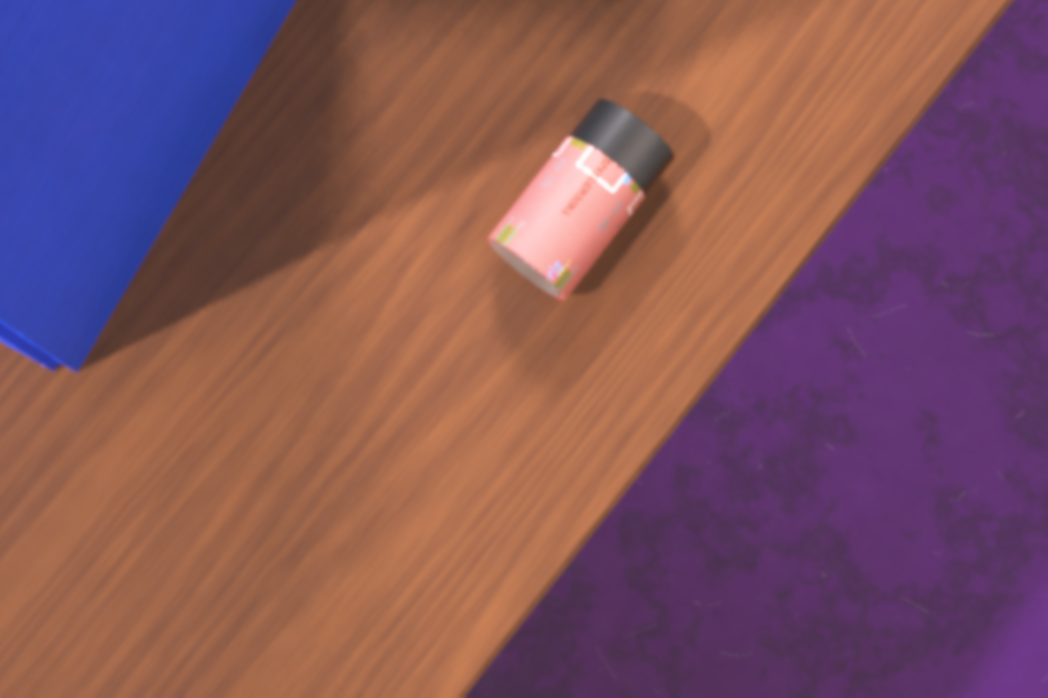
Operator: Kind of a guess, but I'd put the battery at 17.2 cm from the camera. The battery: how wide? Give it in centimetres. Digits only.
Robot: 3.1
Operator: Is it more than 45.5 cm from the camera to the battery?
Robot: Yes
